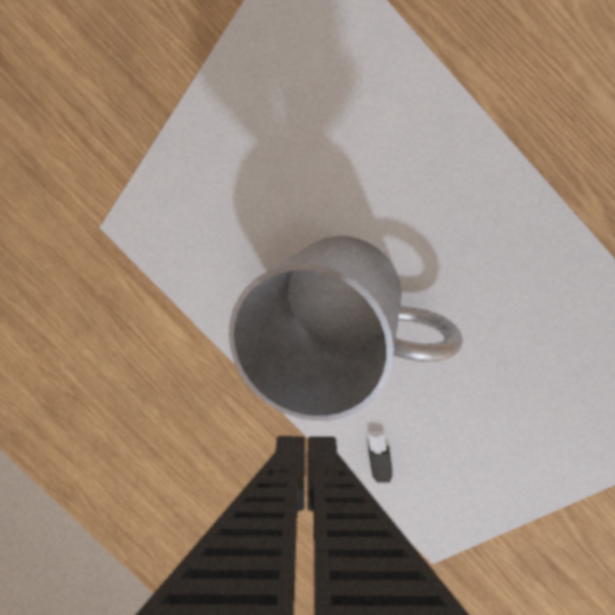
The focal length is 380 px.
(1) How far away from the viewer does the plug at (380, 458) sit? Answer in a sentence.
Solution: In camera coordinates, the plug at (380, 458) has a depth of 30.6 cm.
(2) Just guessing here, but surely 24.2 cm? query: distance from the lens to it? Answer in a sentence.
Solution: The distance between the lens and the plug at (380, 458) is 30.6 cm.
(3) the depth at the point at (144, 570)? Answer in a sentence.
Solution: Relative to the camera, the point at (144, 570) sits at a depth of 46.5 cm.
